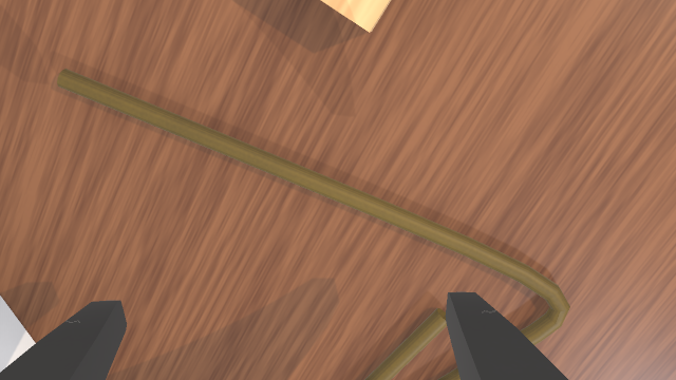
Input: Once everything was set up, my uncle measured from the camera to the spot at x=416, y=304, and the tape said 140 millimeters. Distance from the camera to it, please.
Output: 140 millimeters
